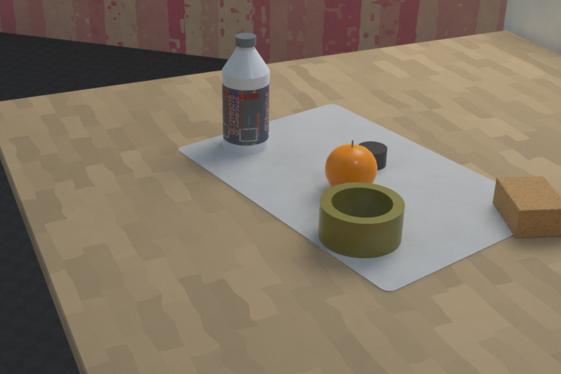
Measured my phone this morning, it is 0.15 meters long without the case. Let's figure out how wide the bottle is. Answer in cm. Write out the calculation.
Distance from the camera ~ 122.4 cm
Opposite edges: (222, 93), (269, 93)
Size in pixels = 269 - 222 = 47 px
Focal length ~ 840 px
True size = distance from the camera * size in pixels / focal length = 122.4 * 47 / 840 = 6.8 cm
